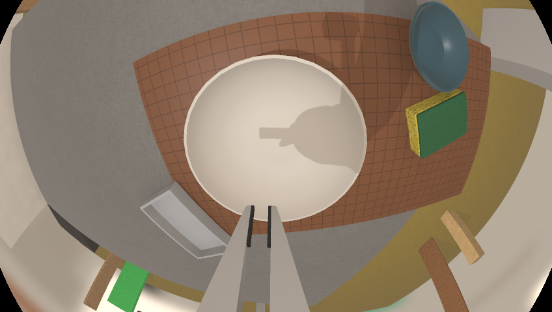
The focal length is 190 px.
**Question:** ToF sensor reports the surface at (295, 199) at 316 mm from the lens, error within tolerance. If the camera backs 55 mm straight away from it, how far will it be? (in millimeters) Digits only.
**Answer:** 371

